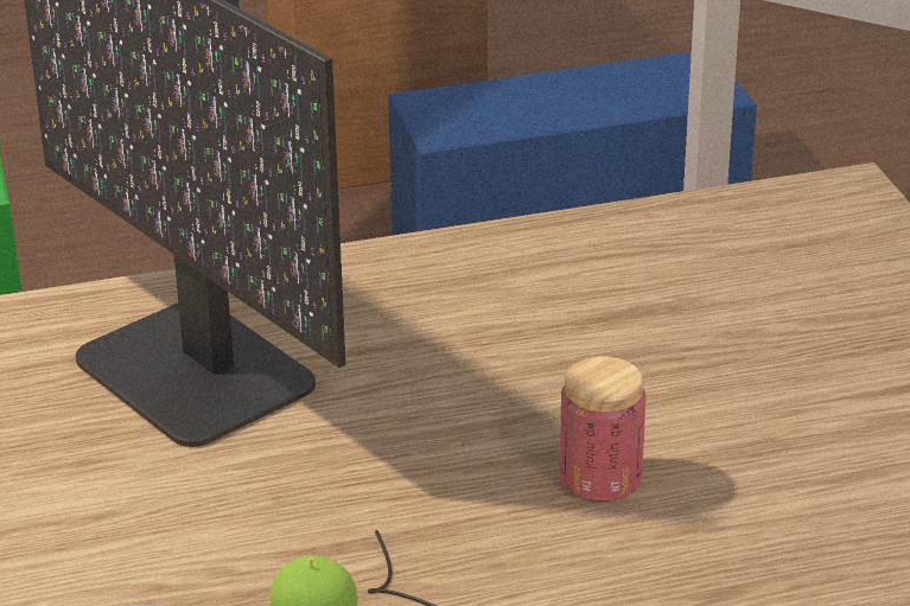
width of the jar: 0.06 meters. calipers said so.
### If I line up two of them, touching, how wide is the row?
0.12 meters

